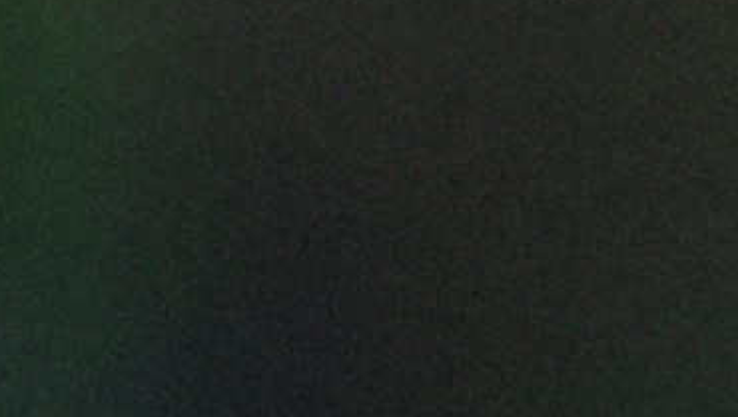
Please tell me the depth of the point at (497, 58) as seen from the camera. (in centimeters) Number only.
56.2
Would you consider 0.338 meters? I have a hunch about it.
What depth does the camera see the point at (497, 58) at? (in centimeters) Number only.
56.2
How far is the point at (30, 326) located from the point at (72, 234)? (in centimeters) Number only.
3
